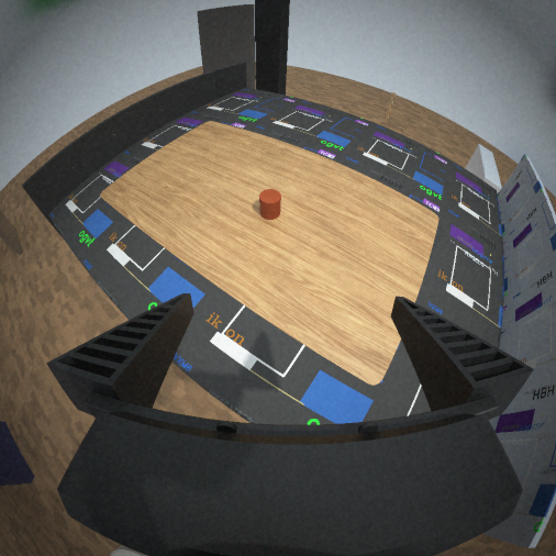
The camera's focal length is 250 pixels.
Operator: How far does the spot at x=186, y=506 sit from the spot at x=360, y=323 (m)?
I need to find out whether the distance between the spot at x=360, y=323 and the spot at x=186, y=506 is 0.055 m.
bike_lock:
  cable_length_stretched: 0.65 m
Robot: 0.334 m
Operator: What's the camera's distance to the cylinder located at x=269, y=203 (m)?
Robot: 0.391 m
